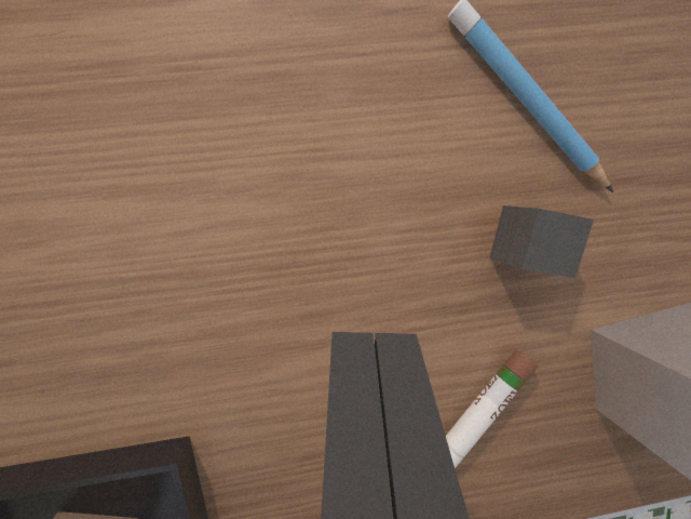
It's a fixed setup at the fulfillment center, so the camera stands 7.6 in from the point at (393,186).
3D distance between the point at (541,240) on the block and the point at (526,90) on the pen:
3.2 in
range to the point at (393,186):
7.6 in
